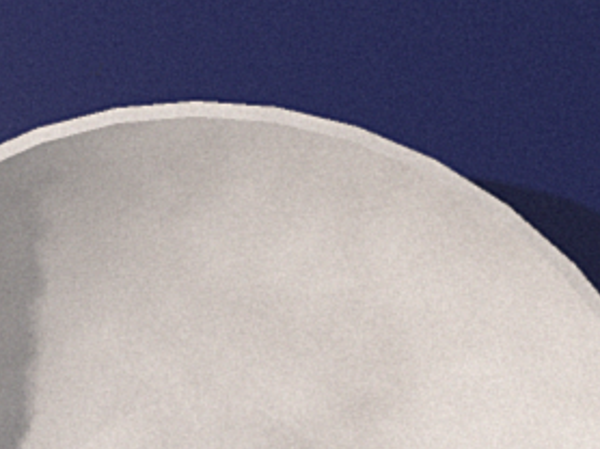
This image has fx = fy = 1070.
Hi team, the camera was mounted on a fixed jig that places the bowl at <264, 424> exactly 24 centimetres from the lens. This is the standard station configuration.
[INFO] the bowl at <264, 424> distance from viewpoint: 24 centimetres.
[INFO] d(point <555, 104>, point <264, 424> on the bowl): 10.5 centimetres.
